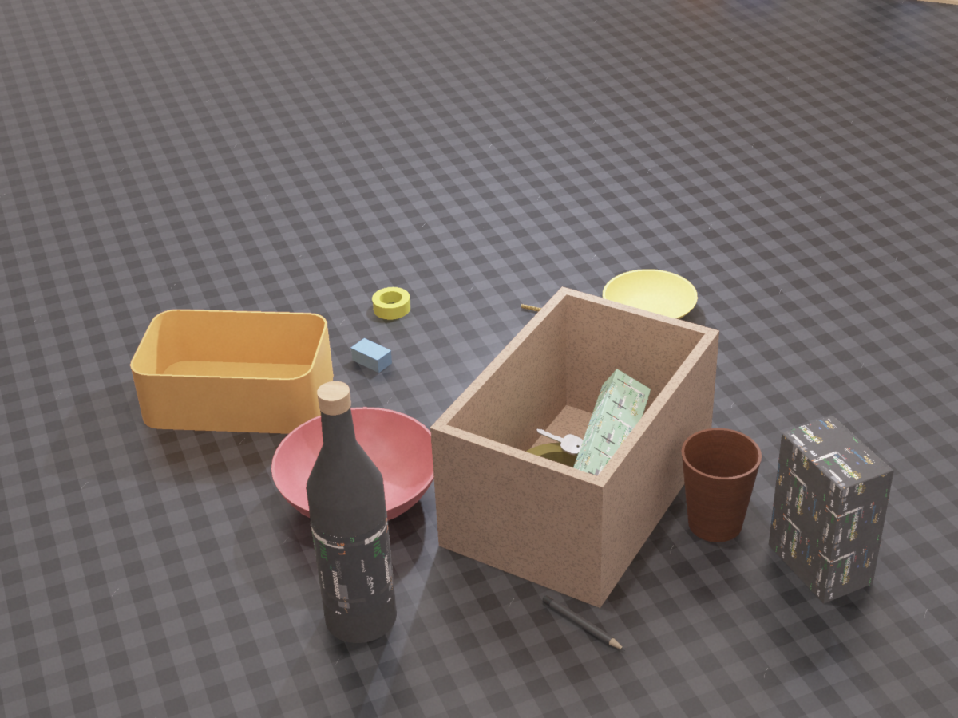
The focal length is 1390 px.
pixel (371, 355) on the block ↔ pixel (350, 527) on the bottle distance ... 0.5m
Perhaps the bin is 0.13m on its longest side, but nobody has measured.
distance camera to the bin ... 1.84m
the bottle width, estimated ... 0.07m
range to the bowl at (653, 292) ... 1.94m
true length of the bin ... 0.25m
